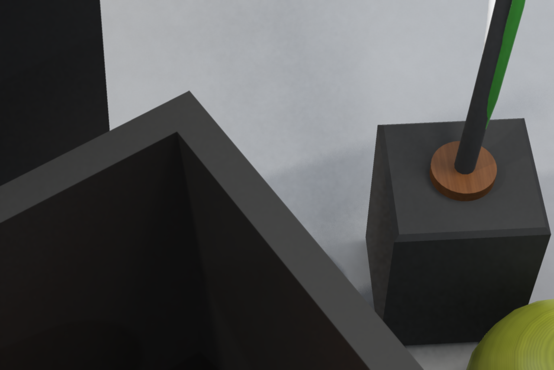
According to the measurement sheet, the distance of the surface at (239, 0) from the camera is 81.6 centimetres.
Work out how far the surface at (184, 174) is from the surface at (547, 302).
20.1 centimetres
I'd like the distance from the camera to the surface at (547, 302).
58.5 centimetres
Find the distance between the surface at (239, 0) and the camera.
81.6 centimetres
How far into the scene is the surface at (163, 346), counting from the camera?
58.6 centimetres
